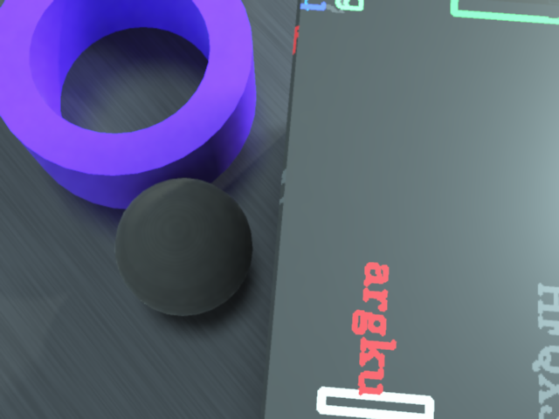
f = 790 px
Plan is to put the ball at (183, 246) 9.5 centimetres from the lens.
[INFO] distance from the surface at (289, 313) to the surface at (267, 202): 21.7 centimetres
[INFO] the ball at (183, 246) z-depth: 30 centimetres
